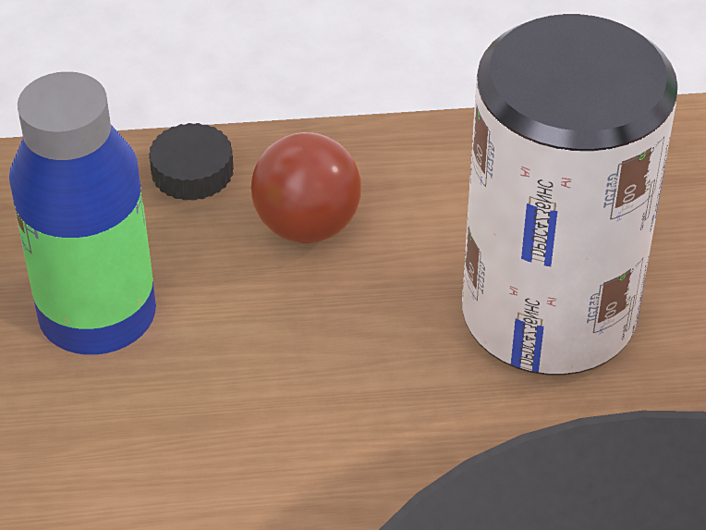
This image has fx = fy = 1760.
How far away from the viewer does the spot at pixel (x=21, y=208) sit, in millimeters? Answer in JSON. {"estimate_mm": 610}
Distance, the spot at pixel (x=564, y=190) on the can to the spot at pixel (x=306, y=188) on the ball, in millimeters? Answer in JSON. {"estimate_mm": 124}
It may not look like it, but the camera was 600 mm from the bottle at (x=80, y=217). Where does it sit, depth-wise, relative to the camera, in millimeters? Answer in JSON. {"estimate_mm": 600}
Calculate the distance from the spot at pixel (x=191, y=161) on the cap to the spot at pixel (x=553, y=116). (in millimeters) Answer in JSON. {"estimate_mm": 193}
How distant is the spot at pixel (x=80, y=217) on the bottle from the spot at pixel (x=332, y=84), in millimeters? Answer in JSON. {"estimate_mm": 1190}
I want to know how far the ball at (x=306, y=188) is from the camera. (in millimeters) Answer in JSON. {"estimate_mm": 660}
